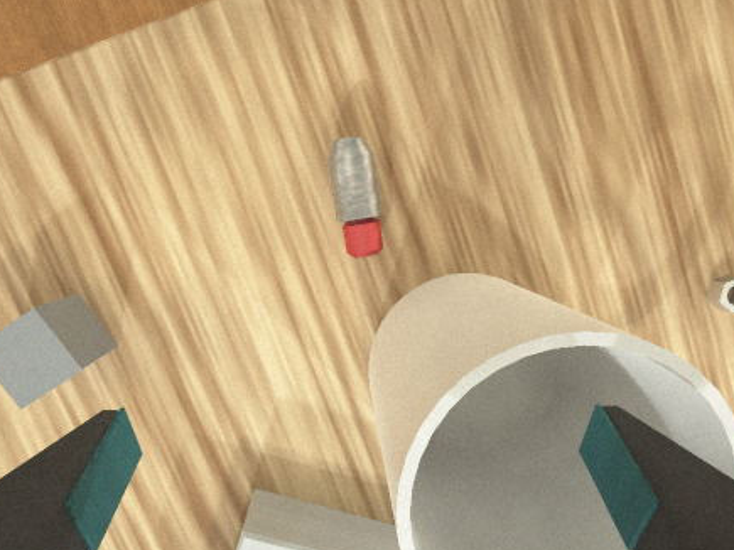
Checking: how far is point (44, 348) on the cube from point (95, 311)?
approximately 1.1 in
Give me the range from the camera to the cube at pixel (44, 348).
approximately 5.8 in
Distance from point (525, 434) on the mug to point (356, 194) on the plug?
approximately 4.7 in
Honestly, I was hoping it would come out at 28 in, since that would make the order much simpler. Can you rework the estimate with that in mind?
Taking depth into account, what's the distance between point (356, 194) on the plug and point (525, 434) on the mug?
approximately 4.7 in
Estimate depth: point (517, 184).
approximately 6.9 in
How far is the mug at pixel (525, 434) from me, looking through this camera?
approximately 7.4 in
